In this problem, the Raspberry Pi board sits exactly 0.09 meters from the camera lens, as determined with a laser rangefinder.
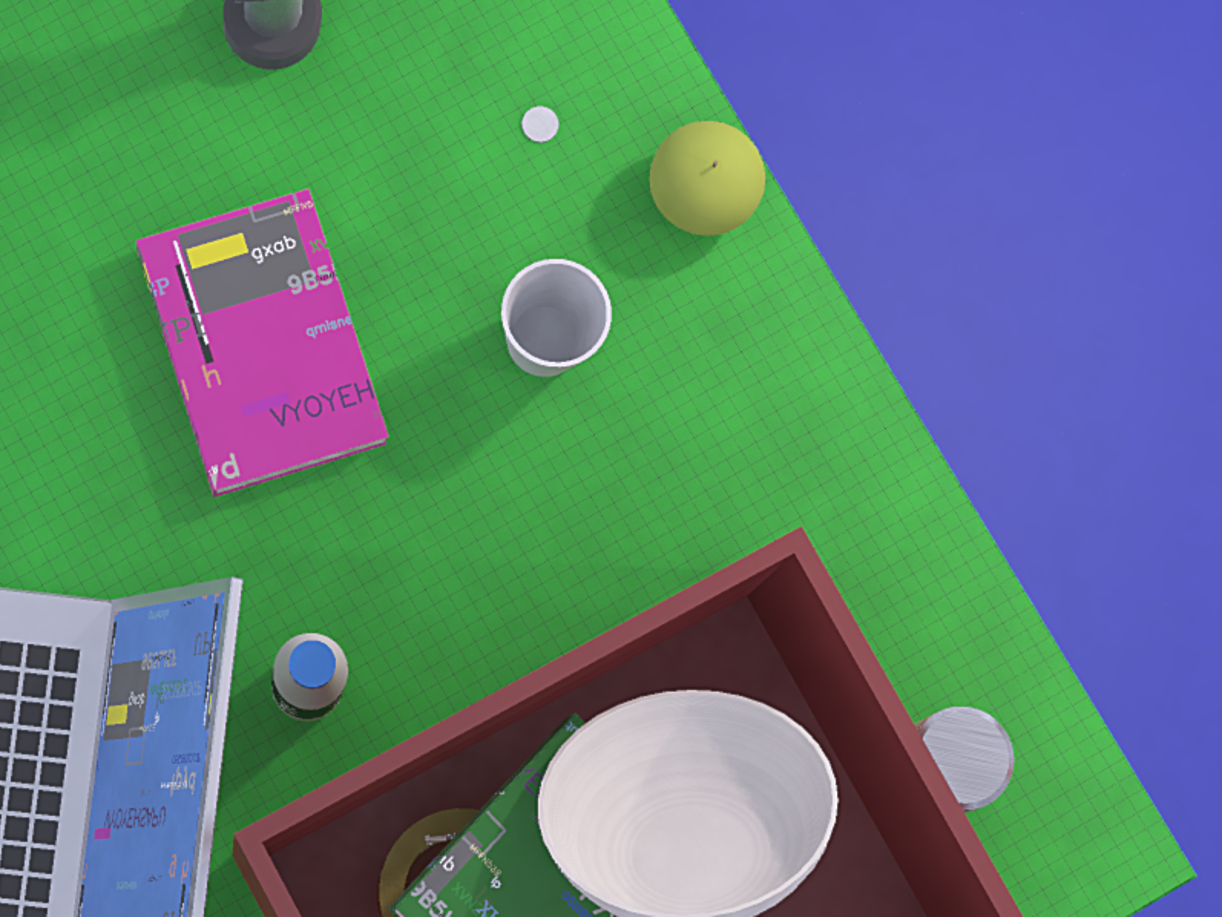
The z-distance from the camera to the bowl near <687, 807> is 2.41 meters.
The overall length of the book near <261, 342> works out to 0.18 meters.
